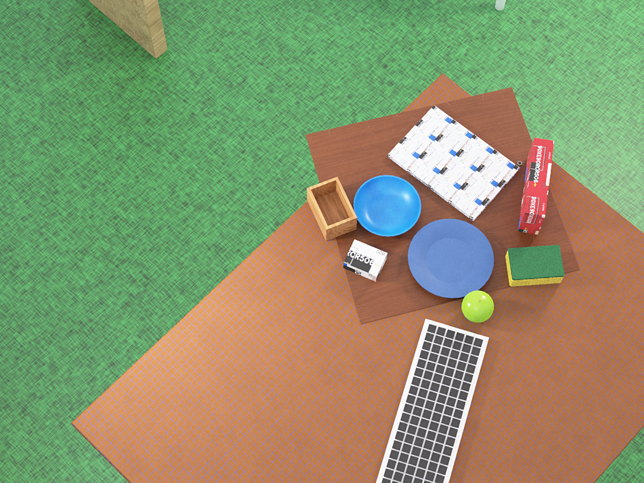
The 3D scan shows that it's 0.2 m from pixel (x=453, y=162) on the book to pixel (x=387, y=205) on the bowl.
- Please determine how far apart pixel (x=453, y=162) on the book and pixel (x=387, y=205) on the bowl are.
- 0.2 m
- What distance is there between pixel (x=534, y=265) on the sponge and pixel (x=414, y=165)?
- 0.39 m
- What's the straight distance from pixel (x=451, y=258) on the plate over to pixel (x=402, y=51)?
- 1.66 m
